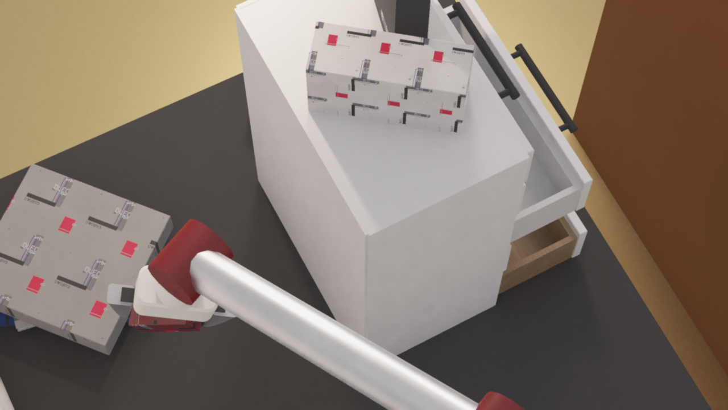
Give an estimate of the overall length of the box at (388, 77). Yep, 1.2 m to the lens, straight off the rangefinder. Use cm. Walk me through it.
Depth ~ 120.0 cm (from the question)
Edges: (307, 64), (468, 90)
Apparent span = sqrt((468 - 307)**2 + (90 - 64)**2) = 163 px
Focal length ~ 1520 px
Real span = depth * apparent span / focal length = 120.0 * 163 / 1520 = 12.9 cm
